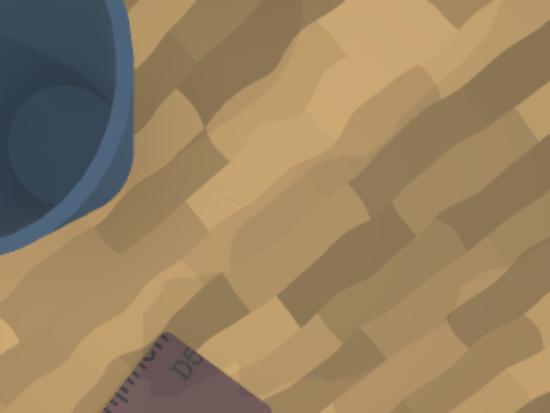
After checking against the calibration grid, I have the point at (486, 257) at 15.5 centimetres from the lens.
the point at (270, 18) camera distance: 14.6 centimetres
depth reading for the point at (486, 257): 15.5 centimetres
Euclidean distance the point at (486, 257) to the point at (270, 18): 9.1 centimetres
